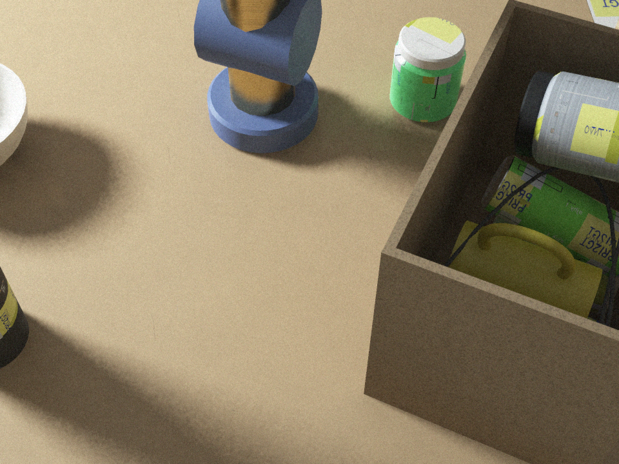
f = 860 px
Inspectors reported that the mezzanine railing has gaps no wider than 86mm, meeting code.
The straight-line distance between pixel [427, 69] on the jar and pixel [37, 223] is 434mm.
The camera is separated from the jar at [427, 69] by 904mm.
